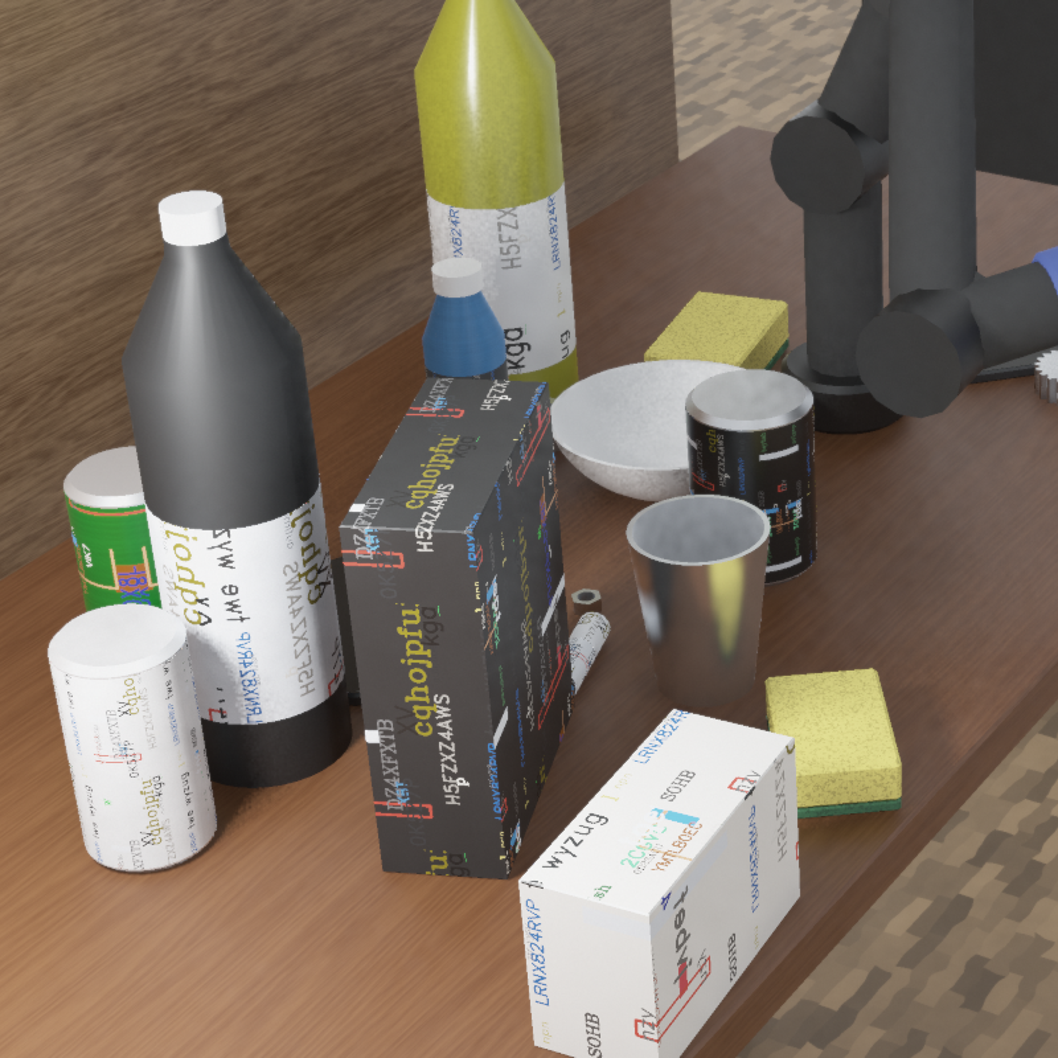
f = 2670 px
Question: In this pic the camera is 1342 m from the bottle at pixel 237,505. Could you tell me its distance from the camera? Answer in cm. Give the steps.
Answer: 1342 m can't be right, so I'll go by the picture.
Physical size ≈ 31.7 cm
Opposite edges: (184, 192), (283, 783)
Size in the image = √((283 − 184)² + (783 − 192)²) = 599 px
Distance from the camera = focal length × physical size / size in the image = 2670 × 31.7 / 599 = 141.3 cm
